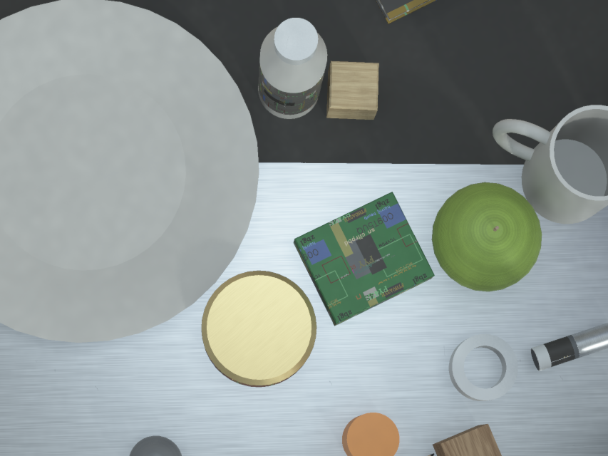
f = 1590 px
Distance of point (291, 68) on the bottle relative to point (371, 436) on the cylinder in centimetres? 26.9
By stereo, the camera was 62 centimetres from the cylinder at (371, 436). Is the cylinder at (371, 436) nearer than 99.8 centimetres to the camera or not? yes
